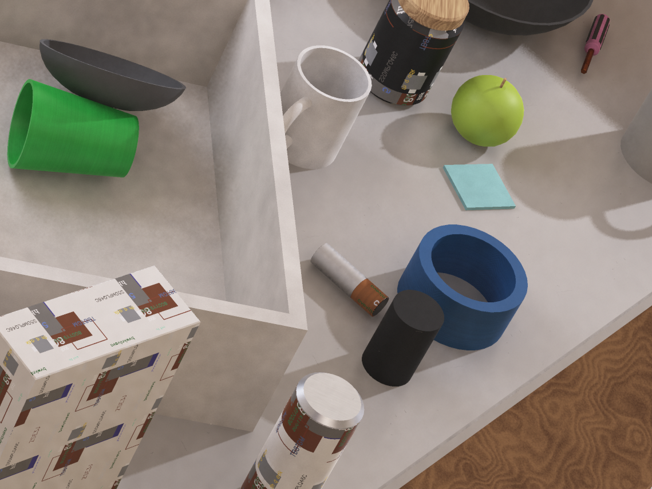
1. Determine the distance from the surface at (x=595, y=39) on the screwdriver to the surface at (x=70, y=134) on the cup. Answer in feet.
2.1 feet.
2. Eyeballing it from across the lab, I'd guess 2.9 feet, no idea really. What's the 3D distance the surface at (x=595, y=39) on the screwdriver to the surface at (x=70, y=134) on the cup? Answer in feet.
2.1 feet.
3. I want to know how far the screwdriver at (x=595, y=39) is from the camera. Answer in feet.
9.1 feet.
